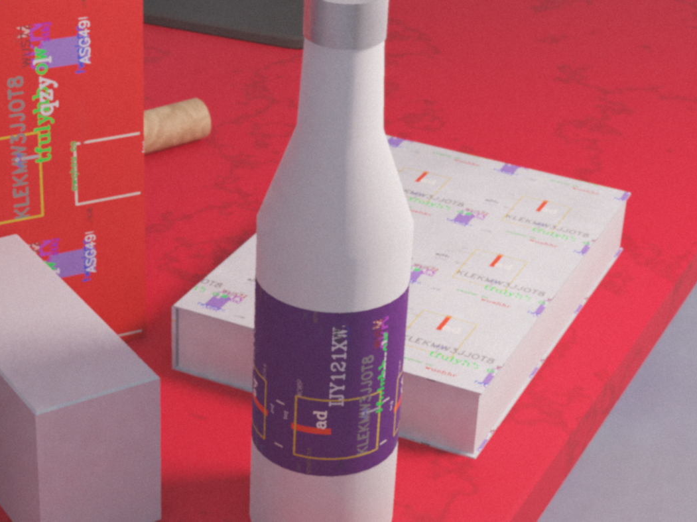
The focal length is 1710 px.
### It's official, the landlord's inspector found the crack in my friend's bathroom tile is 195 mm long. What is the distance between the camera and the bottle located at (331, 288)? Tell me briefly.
It's about 632 mm away.

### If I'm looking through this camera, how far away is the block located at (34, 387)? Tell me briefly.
Its depth is about 662 mm.

